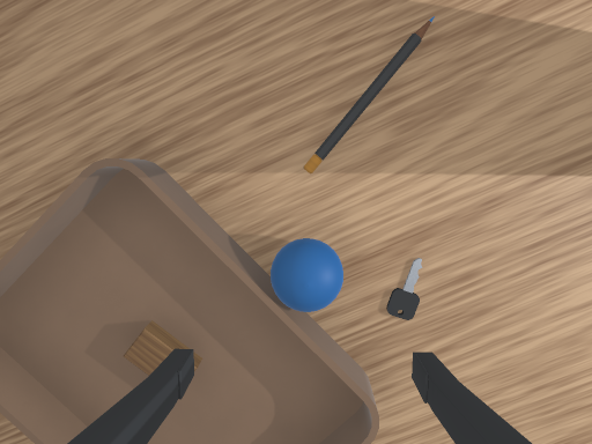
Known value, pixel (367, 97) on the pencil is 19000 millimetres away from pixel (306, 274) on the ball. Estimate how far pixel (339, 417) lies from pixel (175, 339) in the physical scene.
~129 millimetres
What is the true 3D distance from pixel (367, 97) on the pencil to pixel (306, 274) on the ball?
I think there's been a mix-up: it looks like 116 millimetres, not 19000 millimetres.
